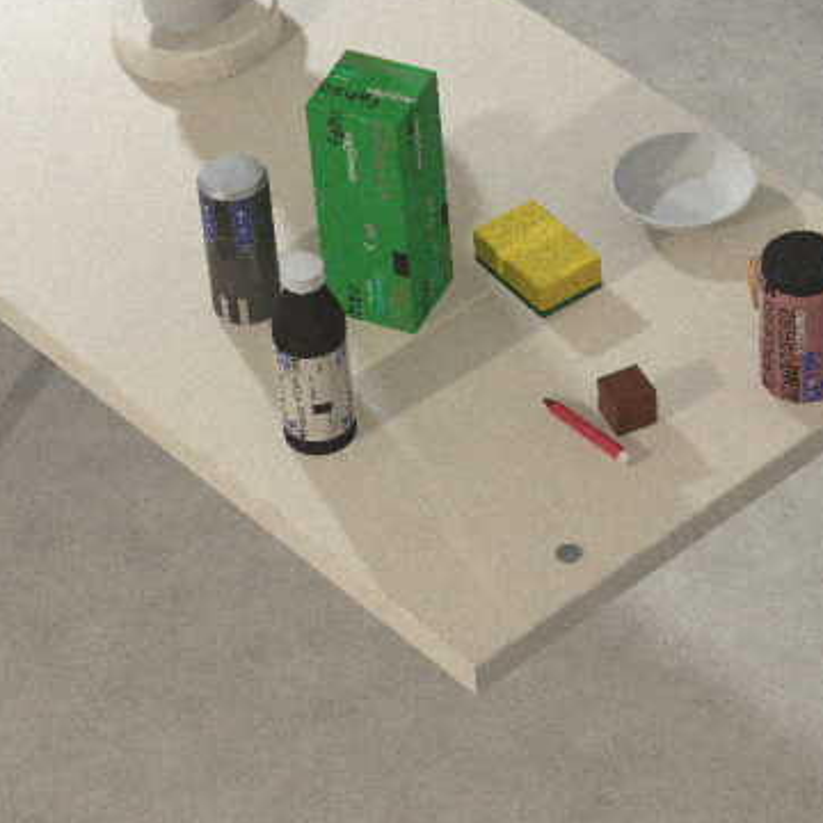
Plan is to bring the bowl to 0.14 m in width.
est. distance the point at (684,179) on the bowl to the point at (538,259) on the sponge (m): 0.17
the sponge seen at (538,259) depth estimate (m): 3.33
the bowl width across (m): 0.11
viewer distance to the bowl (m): 3.44
